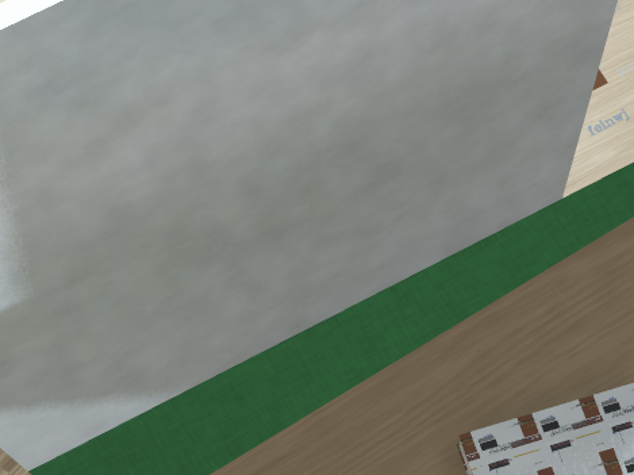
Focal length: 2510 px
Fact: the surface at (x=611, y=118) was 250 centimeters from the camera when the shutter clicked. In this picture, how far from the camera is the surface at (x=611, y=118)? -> 250 centimeters
